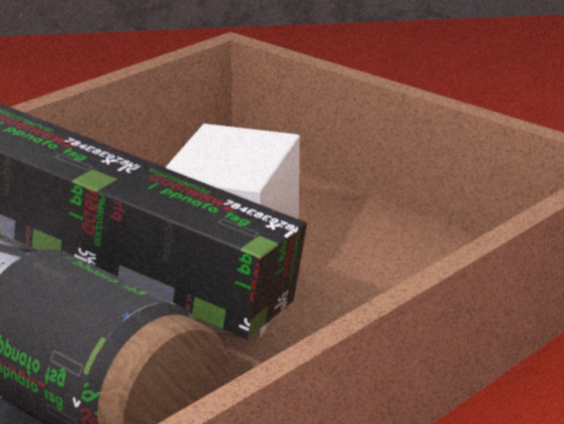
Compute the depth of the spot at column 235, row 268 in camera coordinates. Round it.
63 cm

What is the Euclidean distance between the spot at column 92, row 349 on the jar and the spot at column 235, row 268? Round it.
8 cm

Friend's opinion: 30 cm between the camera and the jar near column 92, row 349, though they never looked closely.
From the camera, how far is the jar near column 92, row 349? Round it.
59 cm

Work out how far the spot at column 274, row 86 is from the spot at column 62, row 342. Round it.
34 cm

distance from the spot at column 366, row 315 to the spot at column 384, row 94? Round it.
27 cm

